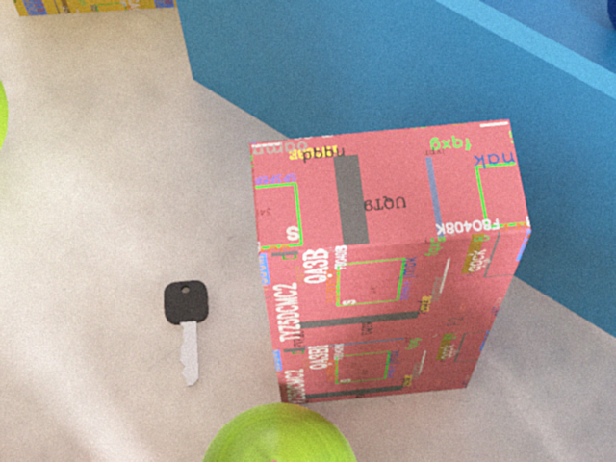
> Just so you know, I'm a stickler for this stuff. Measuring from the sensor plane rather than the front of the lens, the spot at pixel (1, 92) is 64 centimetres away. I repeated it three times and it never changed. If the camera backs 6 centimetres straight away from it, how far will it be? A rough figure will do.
70 centimetres
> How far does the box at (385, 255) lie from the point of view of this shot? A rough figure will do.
about 42 centimetres
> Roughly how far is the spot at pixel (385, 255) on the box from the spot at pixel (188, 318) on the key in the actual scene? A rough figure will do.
about 23 centimetres
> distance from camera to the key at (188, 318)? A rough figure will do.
about 63 centimetres
